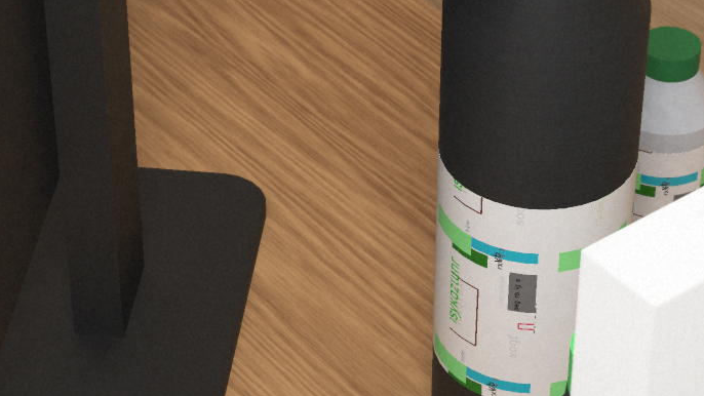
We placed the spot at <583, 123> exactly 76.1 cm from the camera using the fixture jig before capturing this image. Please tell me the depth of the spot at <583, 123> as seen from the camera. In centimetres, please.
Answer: 76.1
